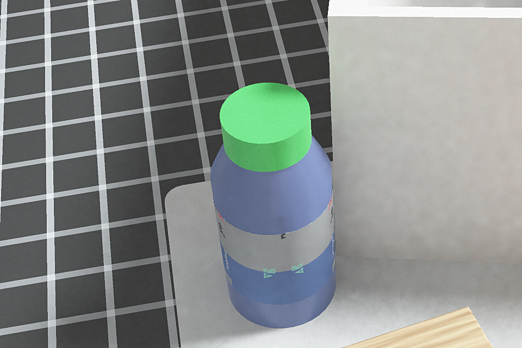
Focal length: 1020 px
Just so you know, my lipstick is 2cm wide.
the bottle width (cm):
4.2
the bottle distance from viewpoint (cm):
34.2
